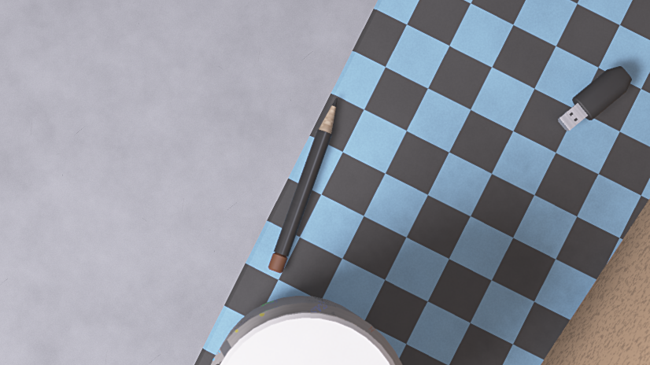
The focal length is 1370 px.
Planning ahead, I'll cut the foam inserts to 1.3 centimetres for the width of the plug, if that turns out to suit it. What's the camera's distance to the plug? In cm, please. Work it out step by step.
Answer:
True size: about 1.4 cm
Edges: (585, 87), (603, 109)
Size in pixels = sqrt((603 - 585)^2 + (109 - 87)^2) = 28 px
Distance = focal length * true size / size in pixels = 1370 * 1.4 / 28 = 68.5 cm
